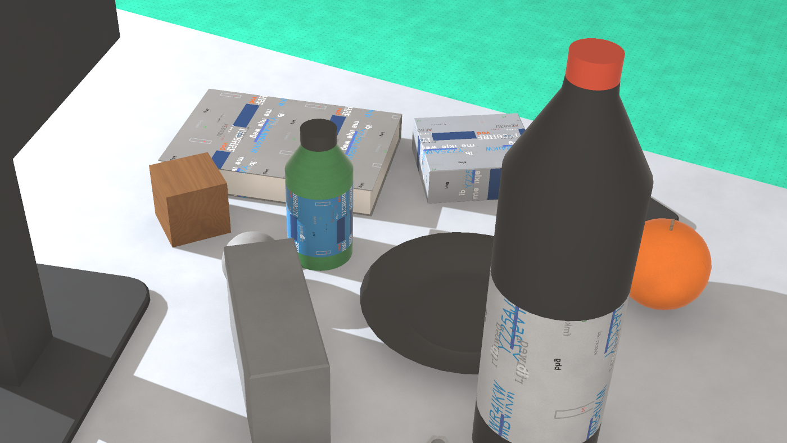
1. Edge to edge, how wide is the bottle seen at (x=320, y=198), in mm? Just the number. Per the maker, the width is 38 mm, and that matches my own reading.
38
